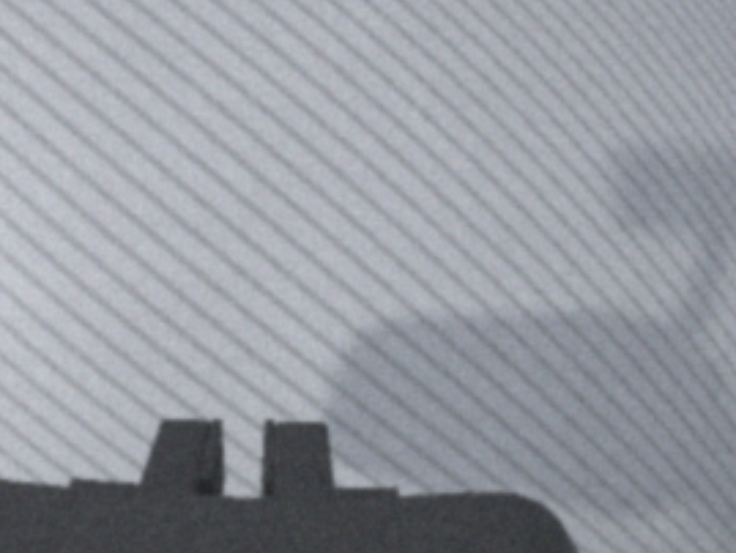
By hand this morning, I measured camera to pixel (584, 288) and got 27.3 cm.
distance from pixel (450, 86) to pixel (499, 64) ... 2.8 cm.
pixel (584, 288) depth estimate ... 27.3 cm.
